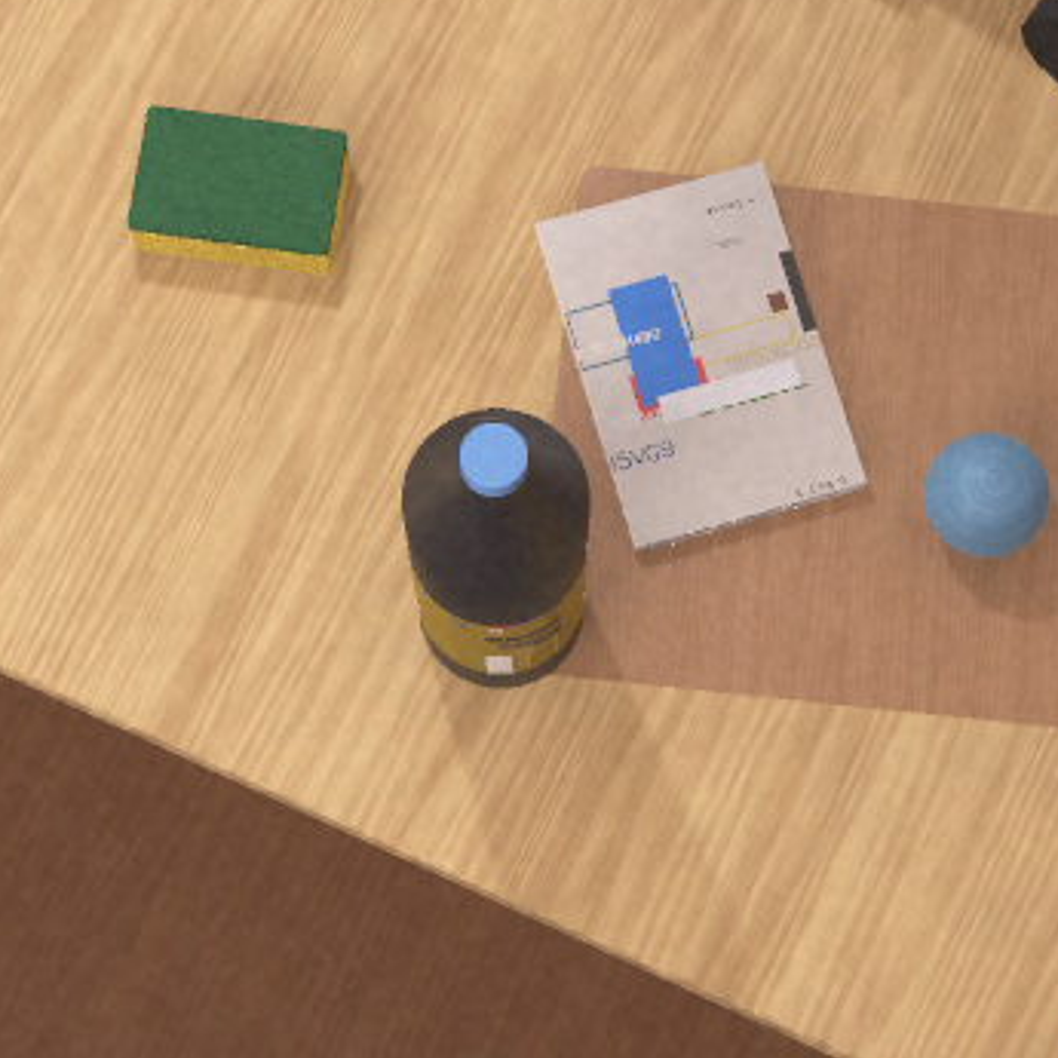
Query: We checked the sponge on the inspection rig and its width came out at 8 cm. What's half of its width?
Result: 4 cm
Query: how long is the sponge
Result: Roughly 12 cm
